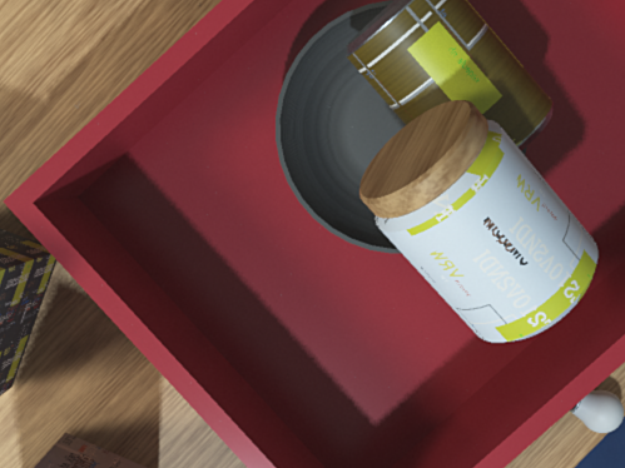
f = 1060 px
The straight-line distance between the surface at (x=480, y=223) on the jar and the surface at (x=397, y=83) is 111 millimetres.
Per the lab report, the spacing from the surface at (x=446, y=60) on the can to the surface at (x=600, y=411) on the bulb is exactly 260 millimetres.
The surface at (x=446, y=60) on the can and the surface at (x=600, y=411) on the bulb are 260 millimetres apart.
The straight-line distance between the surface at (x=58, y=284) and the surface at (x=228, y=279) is 115 millimetres.
